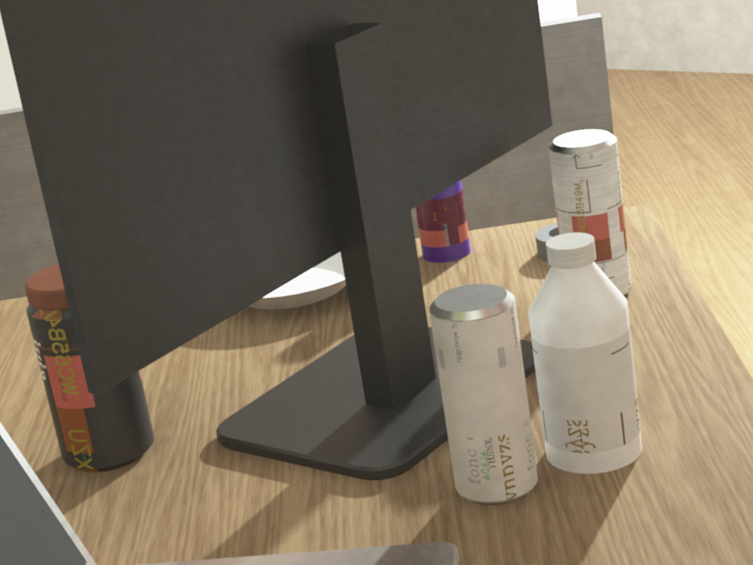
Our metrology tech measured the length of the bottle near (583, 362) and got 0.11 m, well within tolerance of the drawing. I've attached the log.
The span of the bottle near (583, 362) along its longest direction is 0.11 m.
